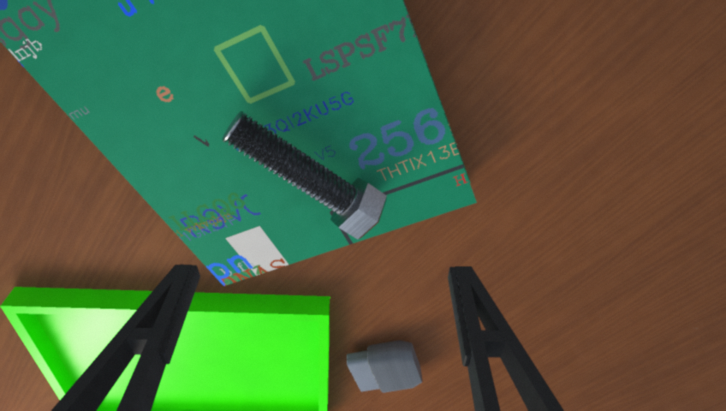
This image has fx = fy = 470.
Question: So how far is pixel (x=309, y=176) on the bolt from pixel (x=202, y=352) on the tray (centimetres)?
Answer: 15.3 centimeters.

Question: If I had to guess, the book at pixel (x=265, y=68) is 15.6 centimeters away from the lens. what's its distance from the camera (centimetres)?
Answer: 15 centimeters.

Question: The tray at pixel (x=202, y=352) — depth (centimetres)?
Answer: 26 centimeters.

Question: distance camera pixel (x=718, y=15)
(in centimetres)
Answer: 15.5 centimeters.

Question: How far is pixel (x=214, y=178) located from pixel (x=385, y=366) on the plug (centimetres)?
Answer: 14 centimeters.

